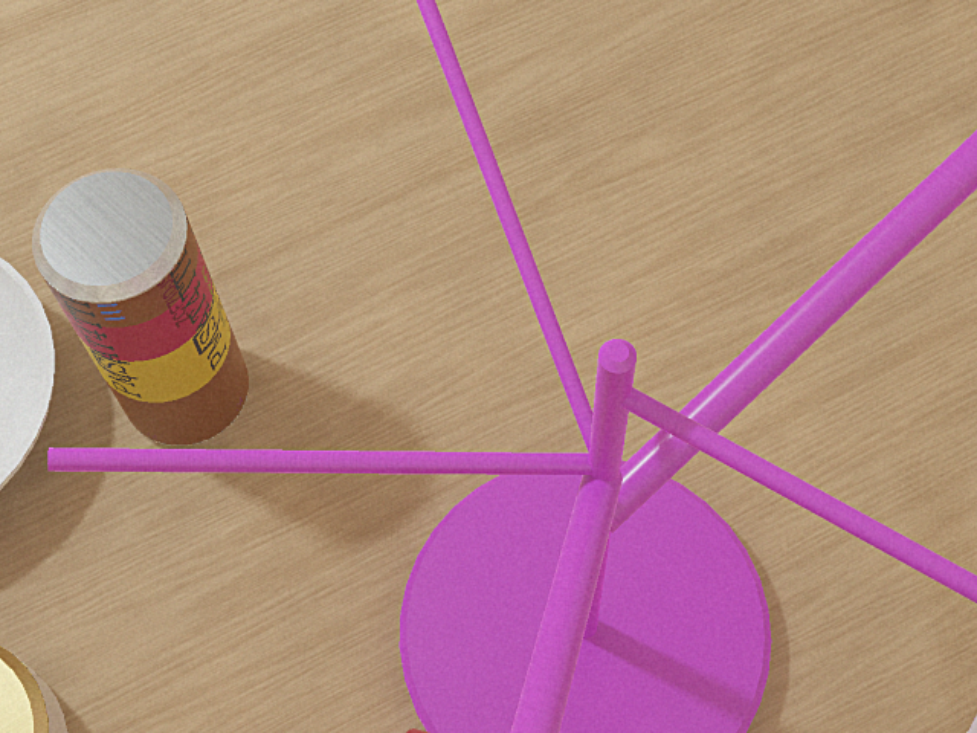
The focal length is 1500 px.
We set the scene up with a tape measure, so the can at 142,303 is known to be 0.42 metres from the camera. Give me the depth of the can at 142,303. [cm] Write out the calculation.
Distance = 42.0 cm (from the question)
There's nothing to calculate: the depth is 42.0 cm.
